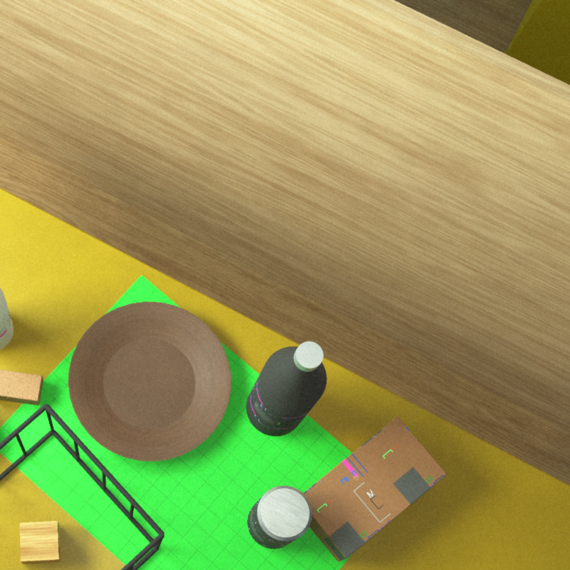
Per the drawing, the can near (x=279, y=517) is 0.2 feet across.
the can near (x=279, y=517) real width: 0.2 feet
